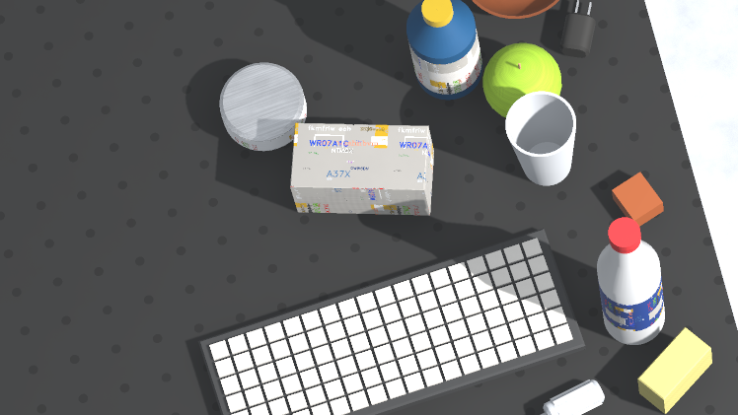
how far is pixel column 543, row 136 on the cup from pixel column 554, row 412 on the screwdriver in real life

0.29 meters

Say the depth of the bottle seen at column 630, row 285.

4.21 meters

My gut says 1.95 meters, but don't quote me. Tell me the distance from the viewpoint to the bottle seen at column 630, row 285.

4.21 meters

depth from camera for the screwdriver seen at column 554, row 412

4.31 meters

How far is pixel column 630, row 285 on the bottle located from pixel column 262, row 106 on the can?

0.46 meters

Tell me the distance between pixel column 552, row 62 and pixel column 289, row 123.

0.27 meters

